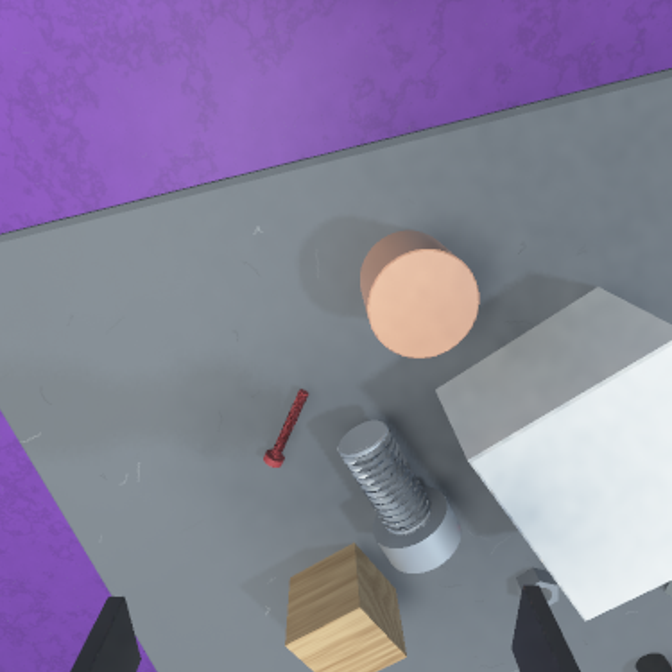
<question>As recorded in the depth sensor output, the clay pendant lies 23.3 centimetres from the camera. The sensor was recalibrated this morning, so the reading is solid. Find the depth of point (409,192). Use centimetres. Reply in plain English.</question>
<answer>It's 16.4 centimetres away.</answer>
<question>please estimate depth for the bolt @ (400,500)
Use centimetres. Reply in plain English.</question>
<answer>Depth: 17.5 centimetres.</answer>
